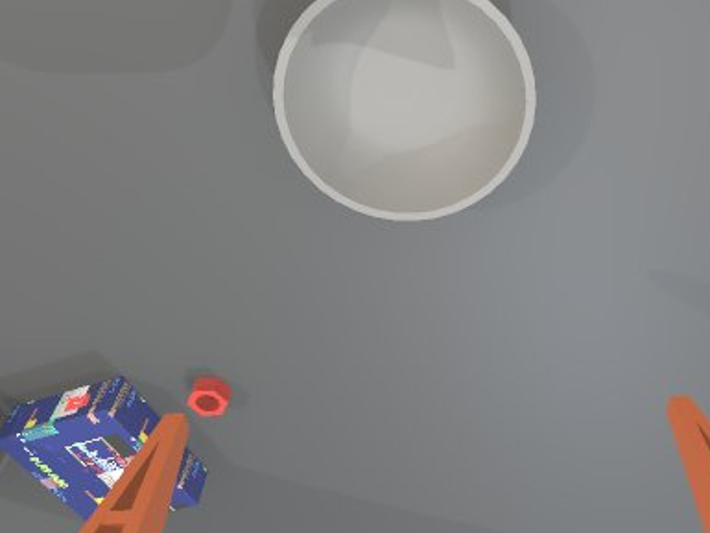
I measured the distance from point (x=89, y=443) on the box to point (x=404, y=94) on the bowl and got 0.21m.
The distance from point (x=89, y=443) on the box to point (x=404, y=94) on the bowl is 0.21m.
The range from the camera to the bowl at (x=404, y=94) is 0.23m.
